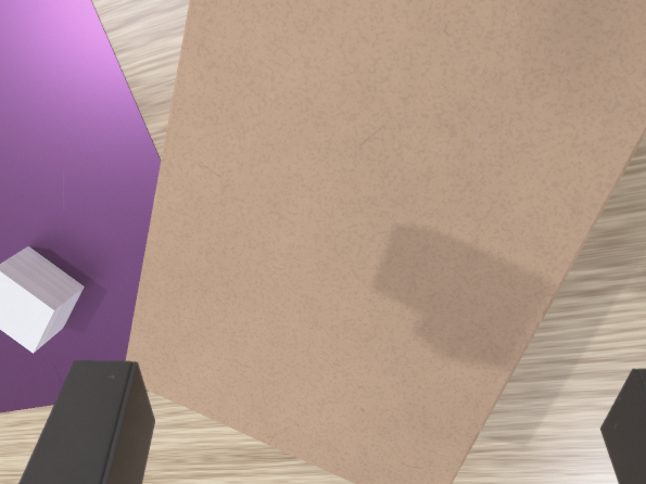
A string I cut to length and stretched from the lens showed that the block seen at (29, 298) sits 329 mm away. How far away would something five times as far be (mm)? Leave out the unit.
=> 1645
